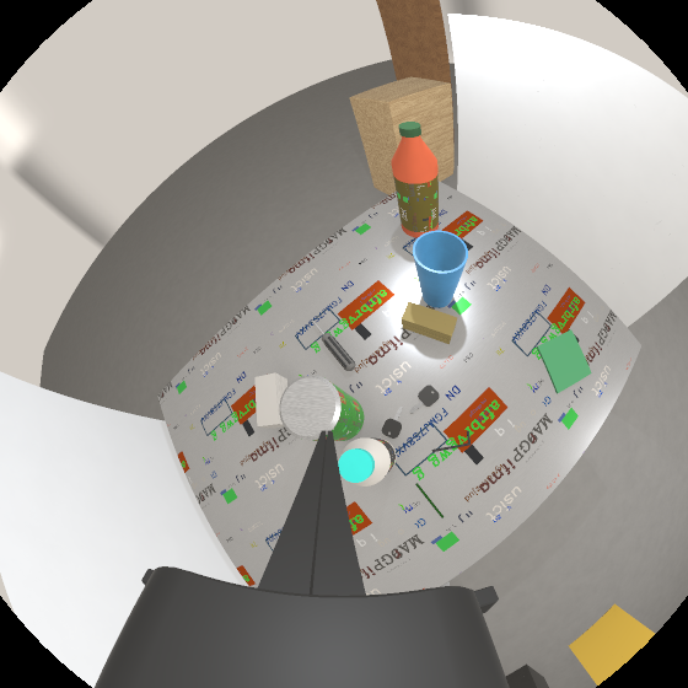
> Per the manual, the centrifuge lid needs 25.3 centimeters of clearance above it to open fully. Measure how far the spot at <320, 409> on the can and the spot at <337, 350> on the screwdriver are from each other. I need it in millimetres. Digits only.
144
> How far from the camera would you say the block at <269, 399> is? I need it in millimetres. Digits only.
357
